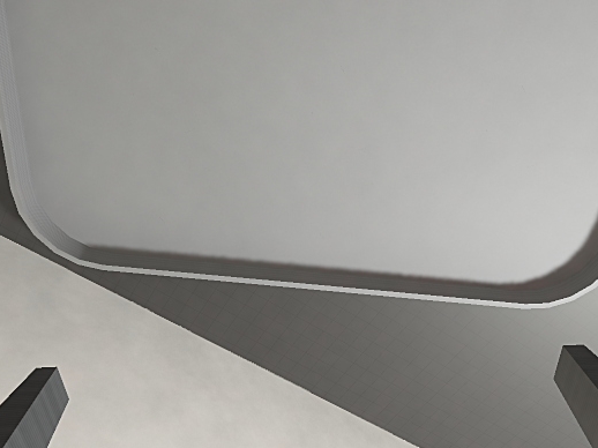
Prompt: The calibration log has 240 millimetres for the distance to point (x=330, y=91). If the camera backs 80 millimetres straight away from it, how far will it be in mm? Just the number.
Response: 320

